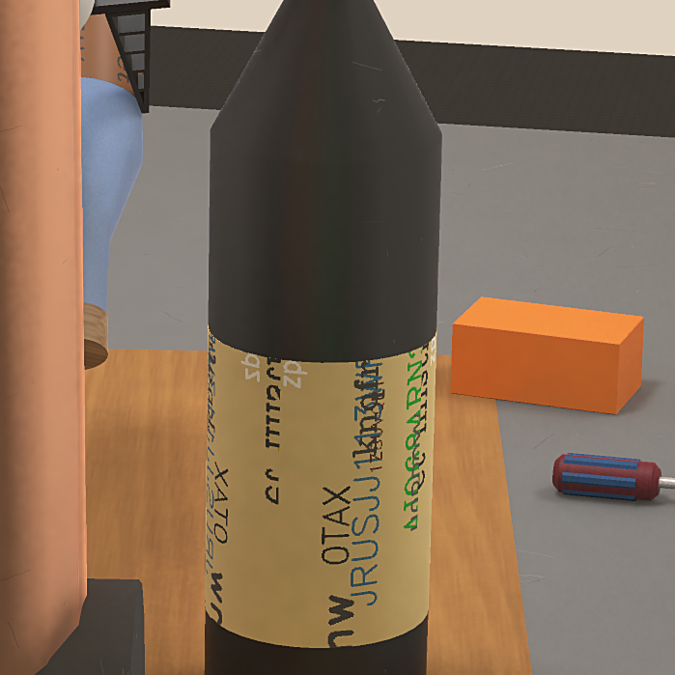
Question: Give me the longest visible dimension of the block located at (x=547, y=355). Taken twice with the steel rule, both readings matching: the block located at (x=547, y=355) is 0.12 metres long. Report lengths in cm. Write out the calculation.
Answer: Physical span = 12.0 cm (from the question)
So the length is 12.0 cm.
